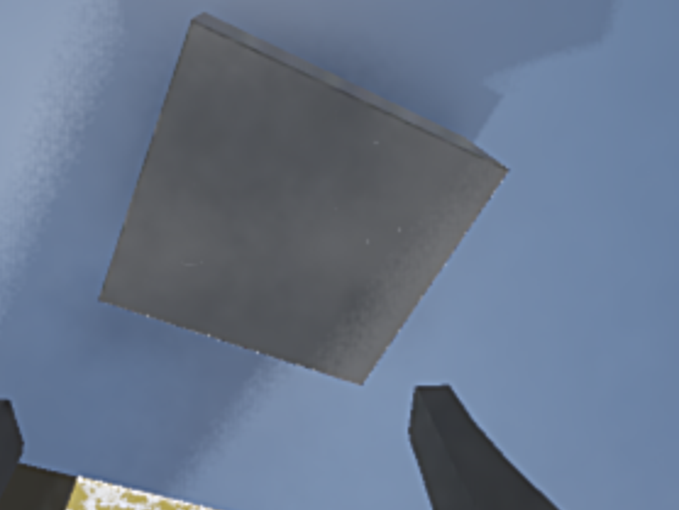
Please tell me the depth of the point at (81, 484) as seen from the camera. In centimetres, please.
124.9 cm
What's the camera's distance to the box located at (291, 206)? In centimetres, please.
15.5 cm
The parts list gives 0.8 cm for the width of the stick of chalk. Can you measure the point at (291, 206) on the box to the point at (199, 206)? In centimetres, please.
2.9 cm
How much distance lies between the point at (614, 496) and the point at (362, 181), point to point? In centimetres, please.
27.9 cm
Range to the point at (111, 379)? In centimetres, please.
22.5 cm
